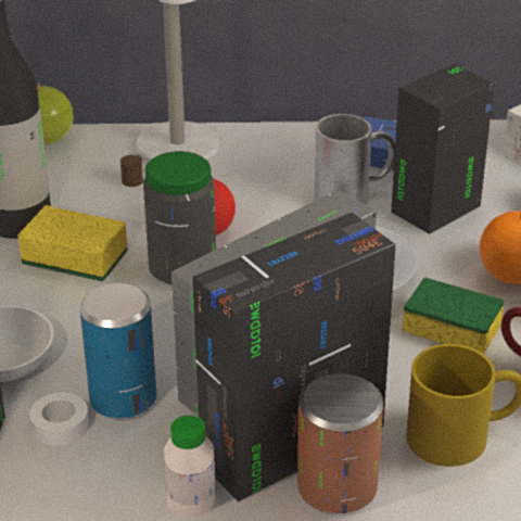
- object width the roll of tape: 53 millimeters
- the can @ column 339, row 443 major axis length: 126 millimeters
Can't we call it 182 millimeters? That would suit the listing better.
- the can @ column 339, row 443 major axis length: 126 millimeters
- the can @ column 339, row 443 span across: 72 millimeters
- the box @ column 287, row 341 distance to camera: 1133 millimeters
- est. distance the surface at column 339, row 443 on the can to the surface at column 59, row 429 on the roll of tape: 285 millimeters
